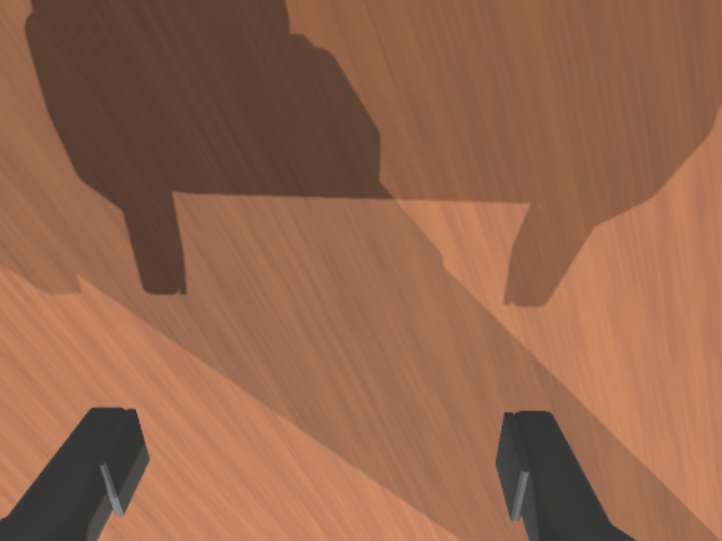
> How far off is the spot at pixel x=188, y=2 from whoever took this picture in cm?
~10cm
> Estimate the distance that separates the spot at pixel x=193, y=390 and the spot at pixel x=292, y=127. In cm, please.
~8cm
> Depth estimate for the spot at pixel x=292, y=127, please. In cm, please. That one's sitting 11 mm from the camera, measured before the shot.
It looks closer to 11cm, so I'd double-check that 11 mm.
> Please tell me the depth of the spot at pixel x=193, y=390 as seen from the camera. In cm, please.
~15cm
